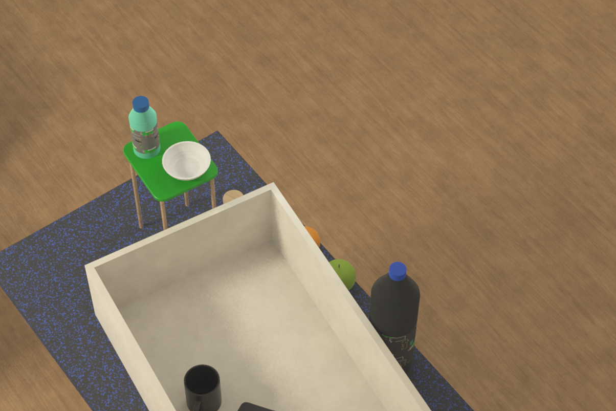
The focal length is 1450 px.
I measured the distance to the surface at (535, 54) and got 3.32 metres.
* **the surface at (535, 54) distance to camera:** 3.32 metres
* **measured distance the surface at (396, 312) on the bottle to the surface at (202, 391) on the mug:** 0.34 metres
